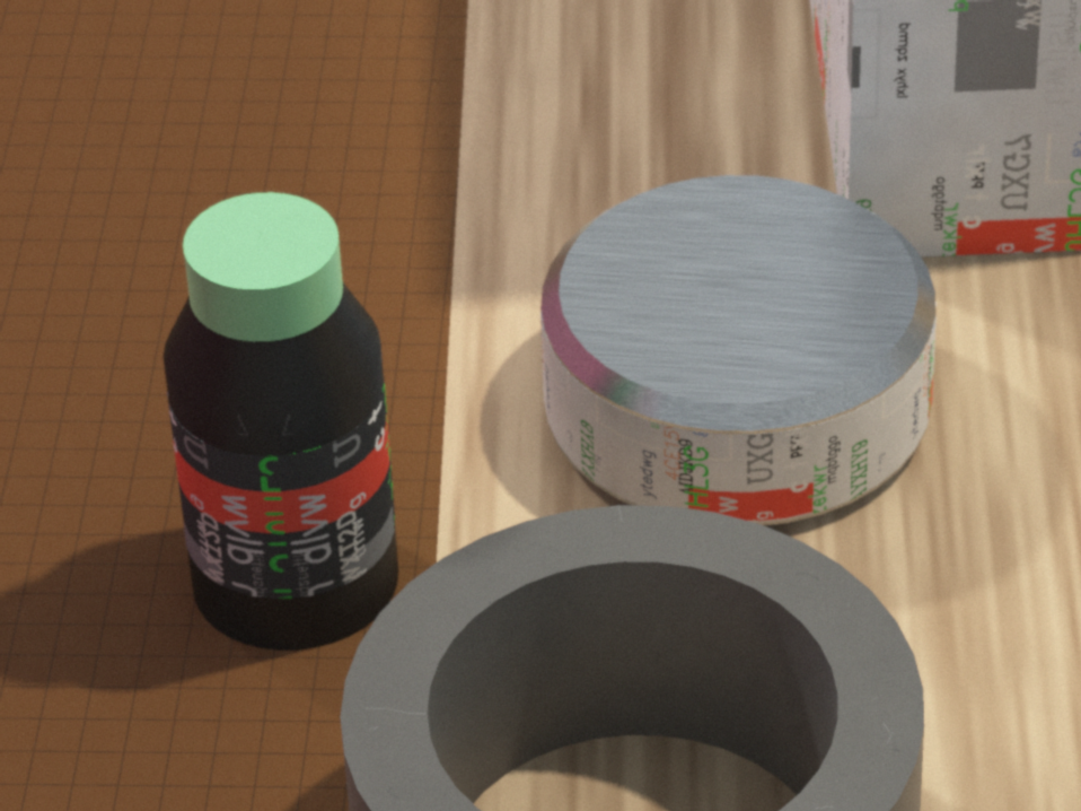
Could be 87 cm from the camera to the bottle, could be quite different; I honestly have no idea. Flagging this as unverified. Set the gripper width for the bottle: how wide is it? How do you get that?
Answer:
Distance from the camera ≈ 75.9 cm
Edge pixels: (172, 433), (387, 409)
Size in pixels = sqrt((387 - 172)^2 + (433 - 409)^2) = 216 px
Focal length ≈ 3810 px
Actual size = distance from the camera * size in pixels / focal length = 75.9 * 216 / 3810 = 4.3 cm
